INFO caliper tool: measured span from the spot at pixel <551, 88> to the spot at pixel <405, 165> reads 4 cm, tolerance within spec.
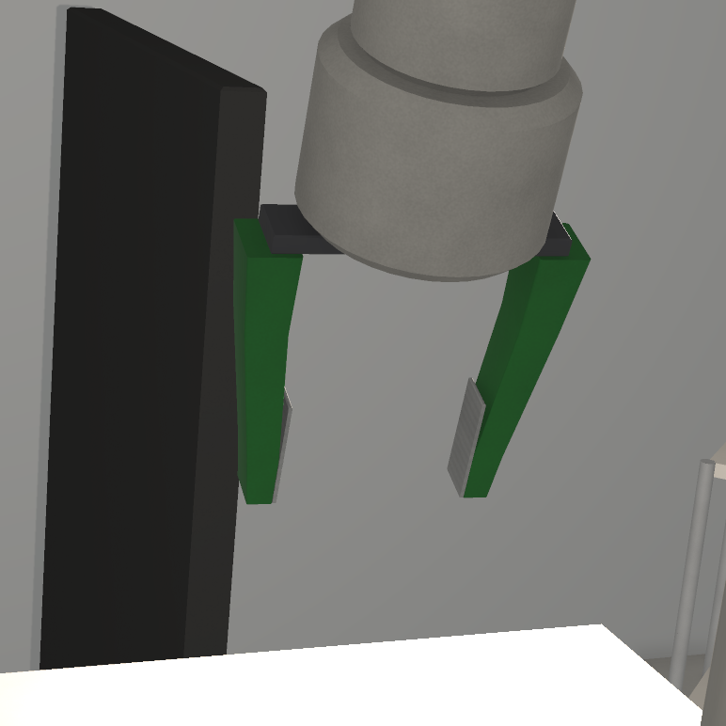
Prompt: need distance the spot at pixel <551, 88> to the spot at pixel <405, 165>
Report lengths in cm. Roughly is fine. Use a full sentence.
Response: The spot at pixel <551, 88> and the spot at pixel <405, 165> are 4 cm apart.

